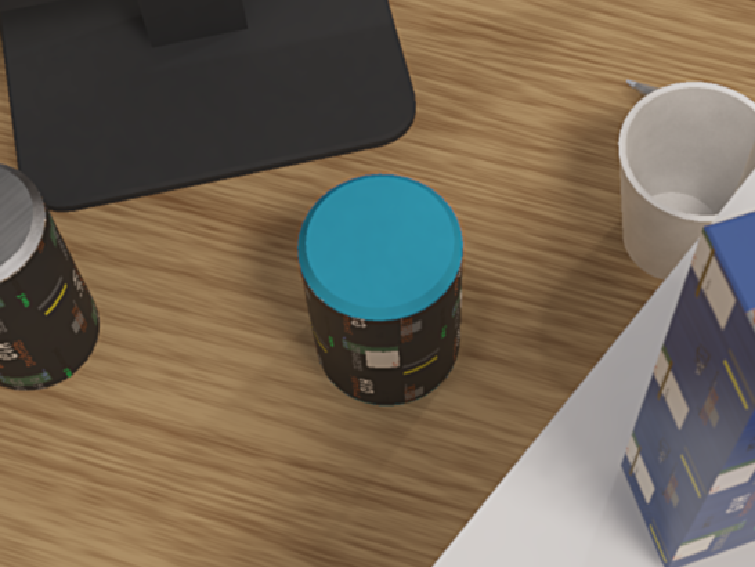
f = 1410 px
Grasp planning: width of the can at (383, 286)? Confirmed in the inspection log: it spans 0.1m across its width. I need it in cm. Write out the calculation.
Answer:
Real size ≈ 10.0 cm, as given
Answer: 10.0 cm
